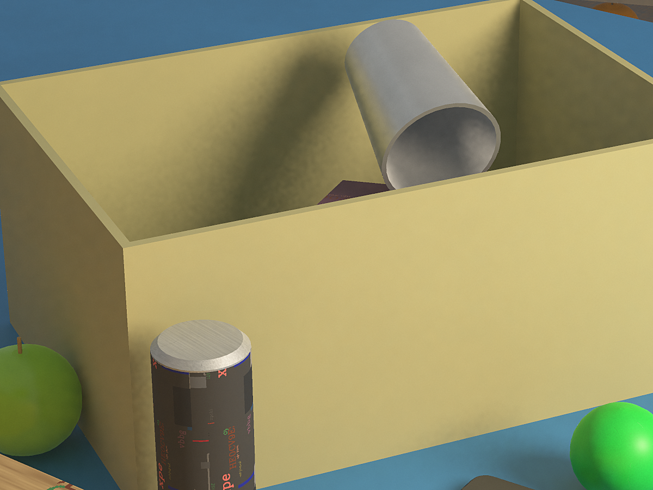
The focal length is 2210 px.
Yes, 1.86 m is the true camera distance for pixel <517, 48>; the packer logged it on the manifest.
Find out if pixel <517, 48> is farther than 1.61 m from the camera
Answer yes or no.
Yes.

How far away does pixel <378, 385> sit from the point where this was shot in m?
~1.55 m.

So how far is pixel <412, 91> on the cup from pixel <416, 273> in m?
~0.18 m.

